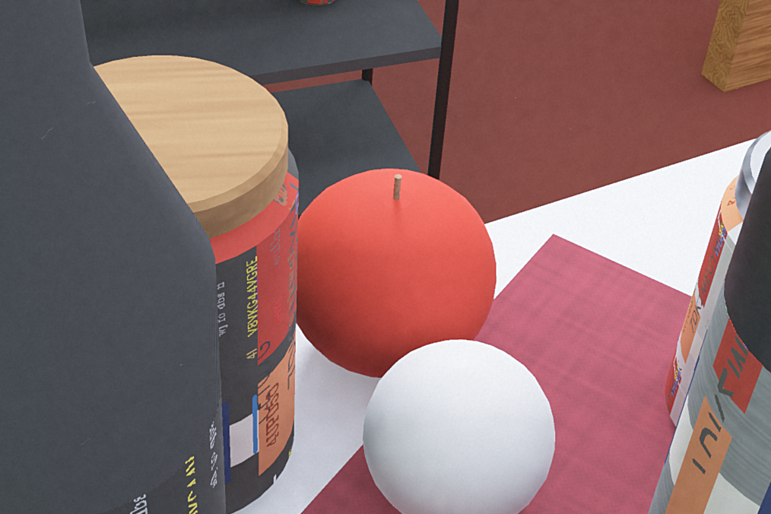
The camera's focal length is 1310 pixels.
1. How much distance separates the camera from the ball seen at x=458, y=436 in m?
0.417
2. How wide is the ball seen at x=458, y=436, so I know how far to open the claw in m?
0.064
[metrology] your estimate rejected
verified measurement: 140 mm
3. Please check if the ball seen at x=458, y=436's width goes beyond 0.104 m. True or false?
true
